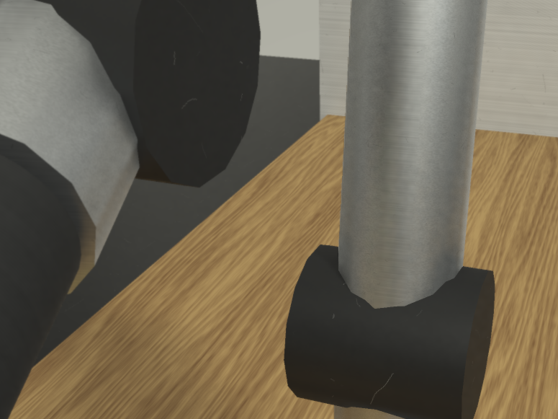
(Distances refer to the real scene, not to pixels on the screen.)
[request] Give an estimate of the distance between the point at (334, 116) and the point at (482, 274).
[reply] Approximately 37 in.
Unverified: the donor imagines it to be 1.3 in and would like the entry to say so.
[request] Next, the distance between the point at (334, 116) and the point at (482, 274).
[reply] Approximately 37 in.
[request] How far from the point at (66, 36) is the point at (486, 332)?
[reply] Approximately 9 in.
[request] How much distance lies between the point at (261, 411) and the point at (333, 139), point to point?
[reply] Approximately 23.9 in.
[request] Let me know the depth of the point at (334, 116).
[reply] Approximately 49.4 in.
